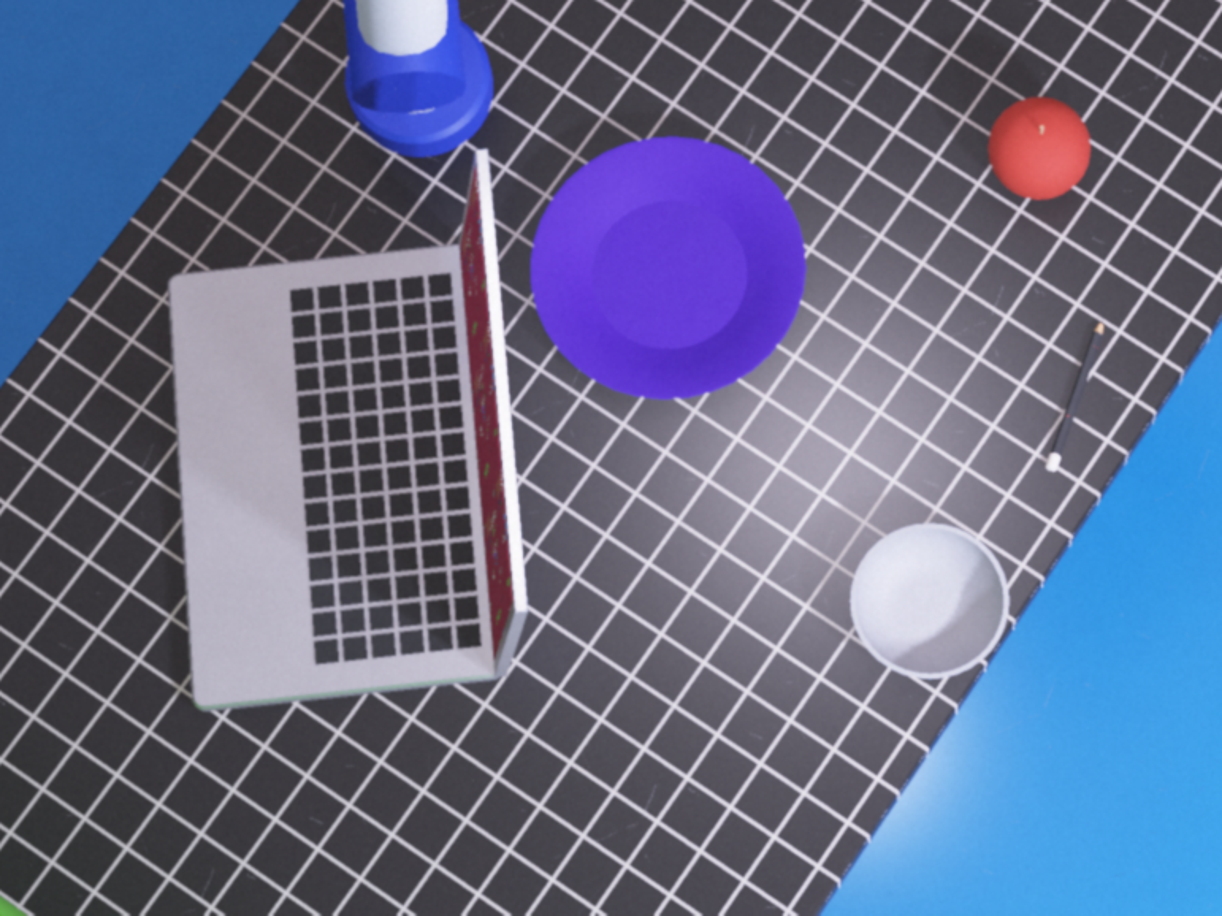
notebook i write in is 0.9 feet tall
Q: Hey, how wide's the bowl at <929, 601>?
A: 0.3 feet
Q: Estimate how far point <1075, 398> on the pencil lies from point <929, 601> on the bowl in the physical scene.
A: 0.6 feet
